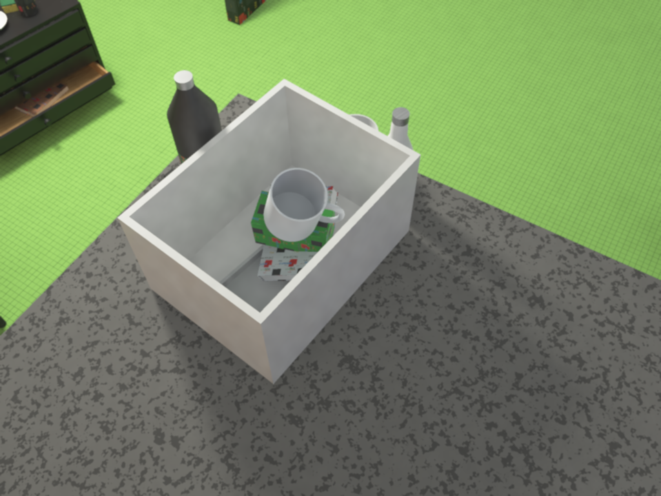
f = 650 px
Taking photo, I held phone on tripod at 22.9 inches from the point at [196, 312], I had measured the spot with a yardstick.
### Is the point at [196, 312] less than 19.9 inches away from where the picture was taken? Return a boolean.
false

